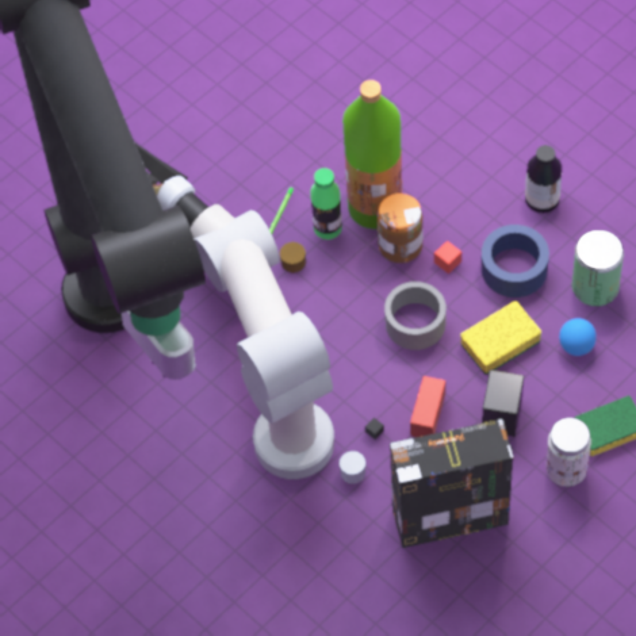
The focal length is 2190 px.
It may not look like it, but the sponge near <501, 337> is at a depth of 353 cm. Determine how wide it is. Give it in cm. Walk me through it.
Distance from the camera ≈ 353.0 cm (from the question)
Edges: (488, 318), (513, 357)
Size in pixels = sqrt((513 - 488)^2 + (357 - 318)^2) = 46 px
True size = distance from the camera * size in pixels / focal length = 353.0 * 46 / 2190 = 7.4 cm
